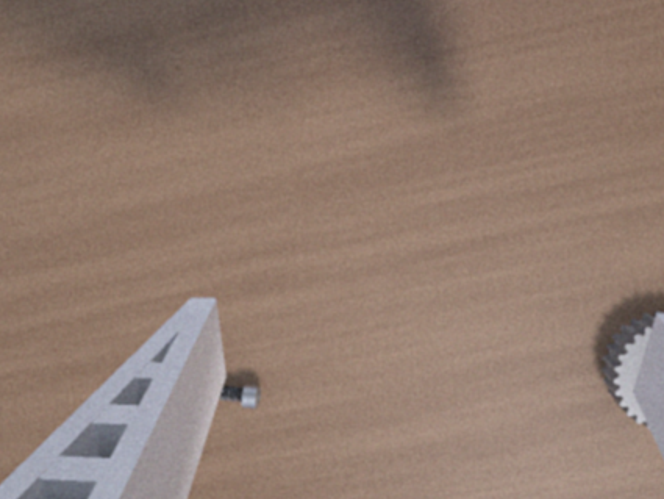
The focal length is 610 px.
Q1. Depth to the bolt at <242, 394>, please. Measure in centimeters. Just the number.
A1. 18.9

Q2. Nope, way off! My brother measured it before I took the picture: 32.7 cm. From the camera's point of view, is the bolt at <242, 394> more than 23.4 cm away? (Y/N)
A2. Y

